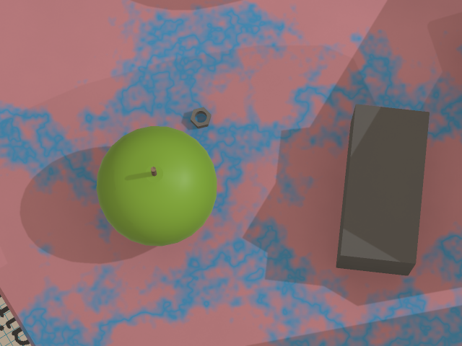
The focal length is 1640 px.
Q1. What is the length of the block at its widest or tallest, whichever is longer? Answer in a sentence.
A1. I'd put the block at 8.5 centimeters.

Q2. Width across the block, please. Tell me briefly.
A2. Roughly 3.9 centimeters.

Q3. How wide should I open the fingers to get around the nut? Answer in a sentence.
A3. My estimate is 1.1 centimeters.

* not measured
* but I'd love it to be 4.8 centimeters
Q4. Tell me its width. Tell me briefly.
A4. Around 1.1 centimeters, I'd say.

